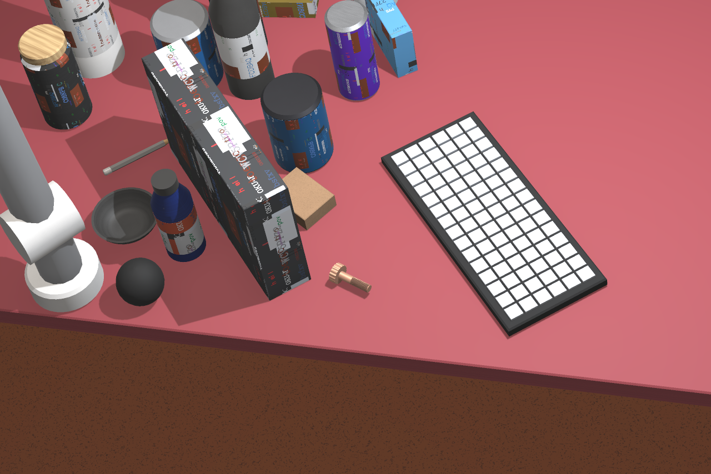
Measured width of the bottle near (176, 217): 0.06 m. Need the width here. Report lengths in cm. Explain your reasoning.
Actual size ≈ 6.0 cm (your figure)
So the width is 6.0 cm.
